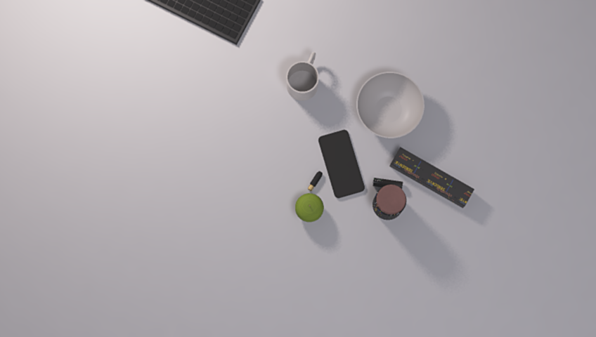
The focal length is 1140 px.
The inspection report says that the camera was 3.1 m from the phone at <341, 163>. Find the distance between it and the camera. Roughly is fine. 3.1 m
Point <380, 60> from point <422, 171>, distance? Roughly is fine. 0.3 m
